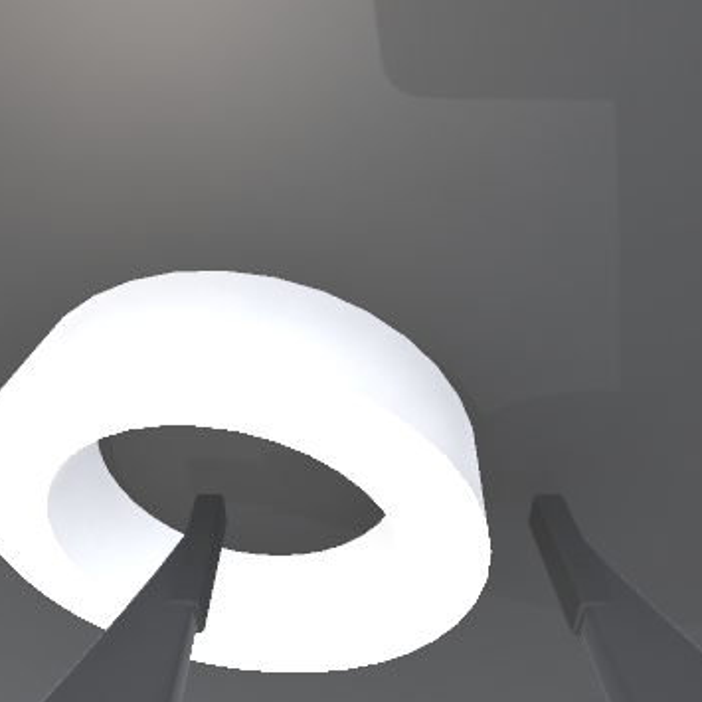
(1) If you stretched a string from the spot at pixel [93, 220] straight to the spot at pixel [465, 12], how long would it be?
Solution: Roughly 2.8 inches.
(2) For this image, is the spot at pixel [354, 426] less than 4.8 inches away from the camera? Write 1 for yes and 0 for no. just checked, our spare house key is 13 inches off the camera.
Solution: 1.
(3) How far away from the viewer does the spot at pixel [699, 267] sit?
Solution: Roughly 3.9 inches.
